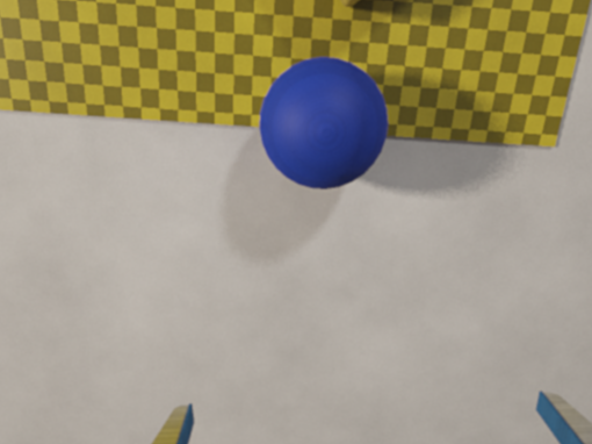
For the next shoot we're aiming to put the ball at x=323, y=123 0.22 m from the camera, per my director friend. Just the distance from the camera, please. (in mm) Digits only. 176
